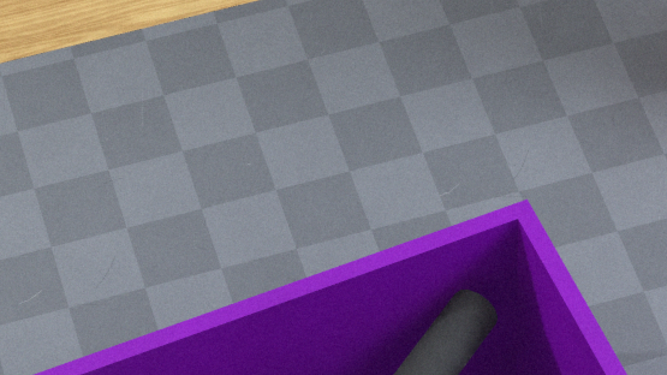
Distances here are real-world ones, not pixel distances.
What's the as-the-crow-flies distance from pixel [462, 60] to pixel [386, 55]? 0.04 m
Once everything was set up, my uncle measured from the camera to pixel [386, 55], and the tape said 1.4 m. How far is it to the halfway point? 0.7 m
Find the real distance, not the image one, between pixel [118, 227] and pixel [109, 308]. 0.04 m
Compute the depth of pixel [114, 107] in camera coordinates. 1.39 m
